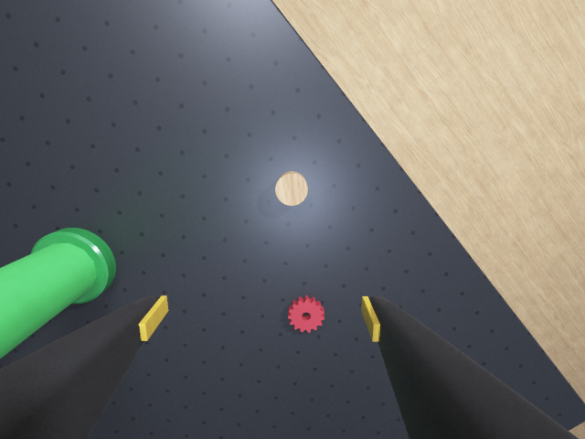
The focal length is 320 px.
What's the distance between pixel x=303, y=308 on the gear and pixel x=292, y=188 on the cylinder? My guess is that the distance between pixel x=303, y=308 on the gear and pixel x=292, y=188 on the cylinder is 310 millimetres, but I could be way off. They're about 150 millimetres apart.
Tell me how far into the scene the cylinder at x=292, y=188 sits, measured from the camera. Close to 346 millimetres.
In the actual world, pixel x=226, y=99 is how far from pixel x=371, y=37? approx 1026 millimetres
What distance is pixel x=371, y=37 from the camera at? That's 1153 millimetres.
